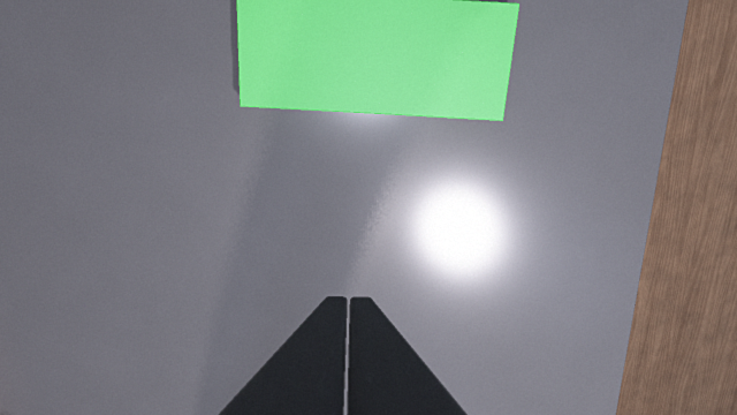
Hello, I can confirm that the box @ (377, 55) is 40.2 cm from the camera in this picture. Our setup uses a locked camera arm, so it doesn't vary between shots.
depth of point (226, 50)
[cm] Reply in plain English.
That's 43 cm.
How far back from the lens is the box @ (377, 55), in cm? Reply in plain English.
According to the information above, 40.2 cm.
